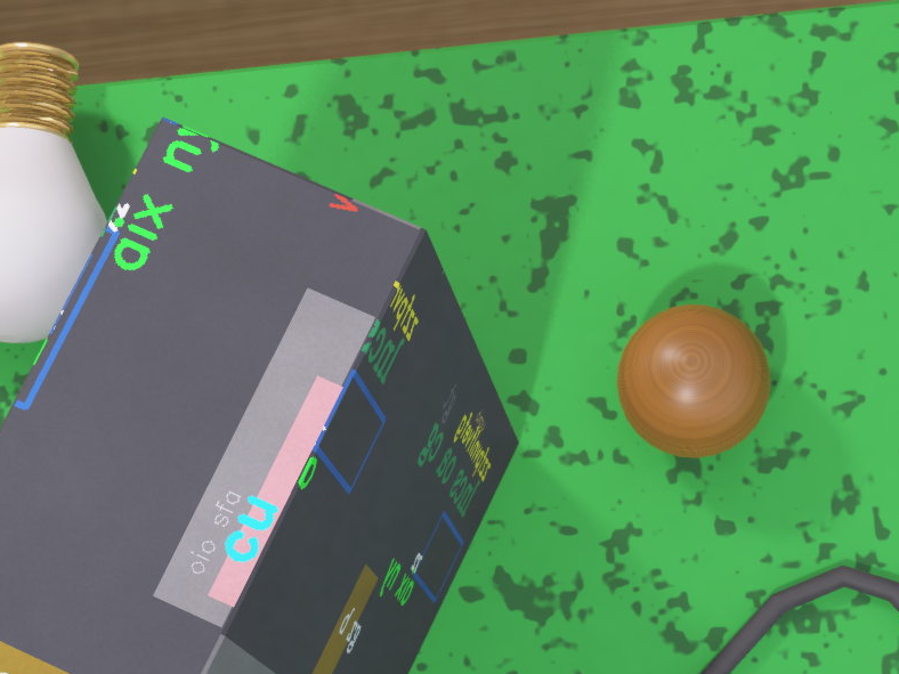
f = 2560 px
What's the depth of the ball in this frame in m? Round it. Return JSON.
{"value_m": 0.69}
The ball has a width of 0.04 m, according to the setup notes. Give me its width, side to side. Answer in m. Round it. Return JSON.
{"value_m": 0.04}
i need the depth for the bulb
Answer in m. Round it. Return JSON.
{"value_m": 0.68}
